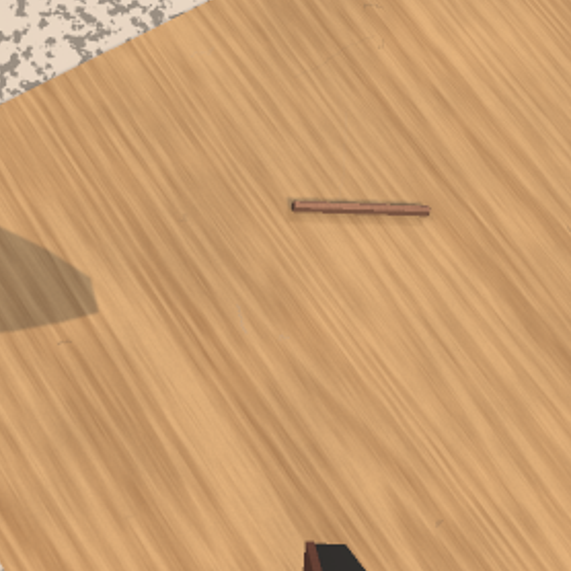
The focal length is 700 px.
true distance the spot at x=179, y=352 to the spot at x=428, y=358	8.8 centimeters
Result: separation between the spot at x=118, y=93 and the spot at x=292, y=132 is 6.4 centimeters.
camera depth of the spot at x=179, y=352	22.3 centimeters
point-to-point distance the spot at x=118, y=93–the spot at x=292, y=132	6.4 centimeters
